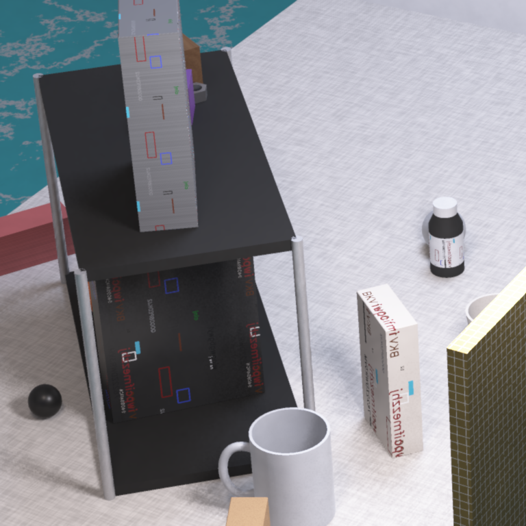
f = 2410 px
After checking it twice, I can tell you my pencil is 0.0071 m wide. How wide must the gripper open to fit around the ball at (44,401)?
0.04 m.

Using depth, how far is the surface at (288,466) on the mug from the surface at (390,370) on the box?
0.18 m.

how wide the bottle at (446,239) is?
0.04 m.

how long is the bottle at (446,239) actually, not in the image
0.1 m.

